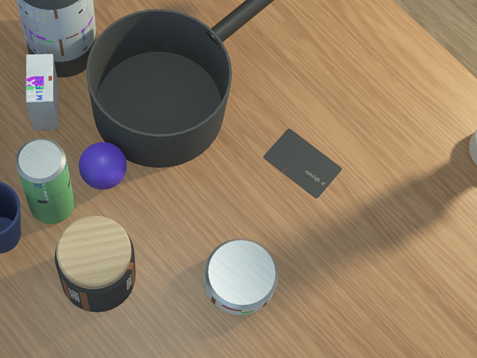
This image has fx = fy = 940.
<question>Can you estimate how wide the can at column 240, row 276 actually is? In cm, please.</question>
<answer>8.4 centimetres</answer>
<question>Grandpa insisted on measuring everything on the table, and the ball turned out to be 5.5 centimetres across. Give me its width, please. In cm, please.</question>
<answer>5.5 centimetres</answer>
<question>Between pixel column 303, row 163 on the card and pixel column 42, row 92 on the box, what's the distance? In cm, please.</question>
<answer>32.8 centimetres</answer>
